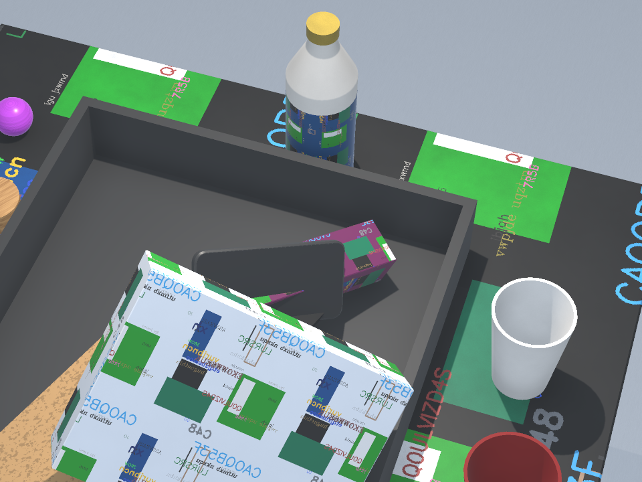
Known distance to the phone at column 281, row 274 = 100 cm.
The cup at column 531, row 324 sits 102 cm from the camera.
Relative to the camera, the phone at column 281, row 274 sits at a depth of 100 cm.
